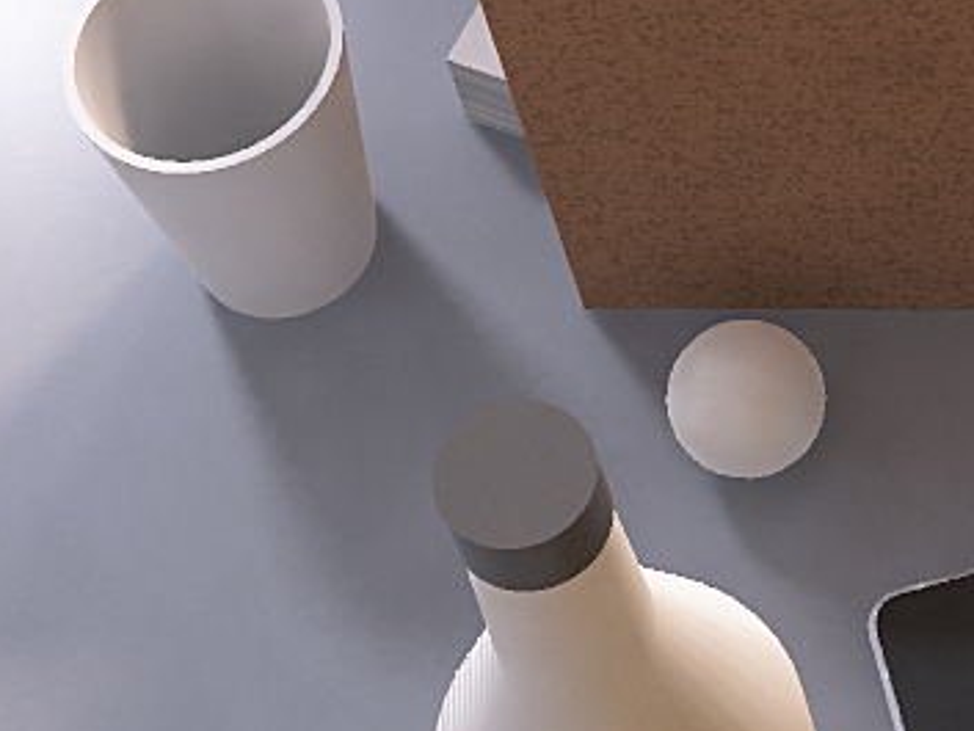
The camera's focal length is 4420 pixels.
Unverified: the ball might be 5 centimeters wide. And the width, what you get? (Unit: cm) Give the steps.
Depth ≈ 109.8 cm
Opposite edges: (669, 398), (823, 398)
Span in pixels = 823 − 669 = 154 px
Physical span = depth × span in pixels ÷ focal length = 109.8 × 154 ÷ 4420 = 3.8 cm
